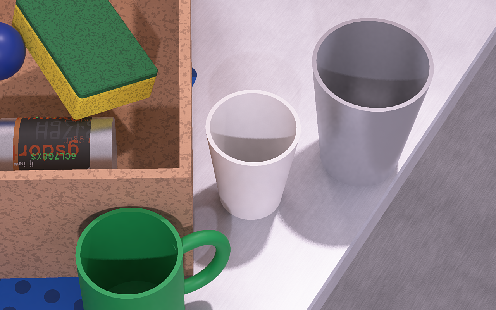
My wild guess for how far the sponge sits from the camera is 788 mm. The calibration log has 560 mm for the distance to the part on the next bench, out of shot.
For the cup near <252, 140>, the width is 60 mm.
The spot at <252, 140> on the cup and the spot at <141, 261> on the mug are 126 mm apart.
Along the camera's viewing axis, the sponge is 935 mm out.
